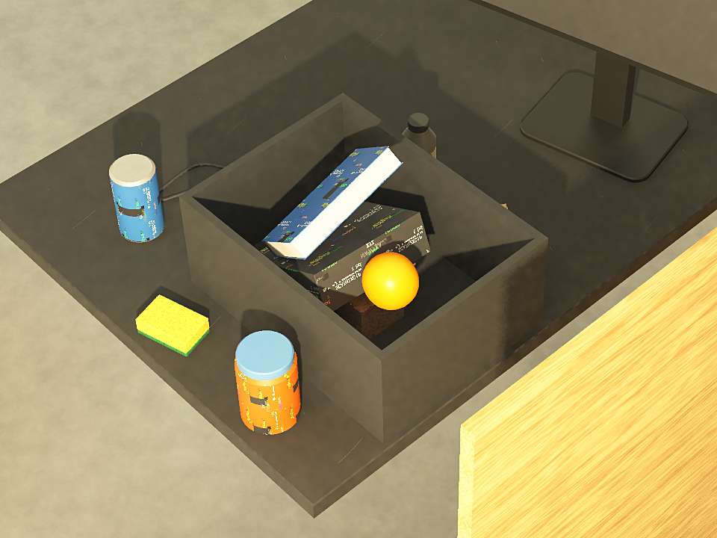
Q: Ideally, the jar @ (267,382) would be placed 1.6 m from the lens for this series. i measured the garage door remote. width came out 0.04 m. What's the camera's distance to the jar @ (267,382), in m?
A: 2.16 m.
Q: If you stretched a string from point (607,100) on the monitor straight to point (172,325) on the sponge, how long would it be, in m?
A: 0.76 m.
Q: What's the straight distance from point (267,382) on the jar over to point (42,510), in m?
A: 1.21 m.
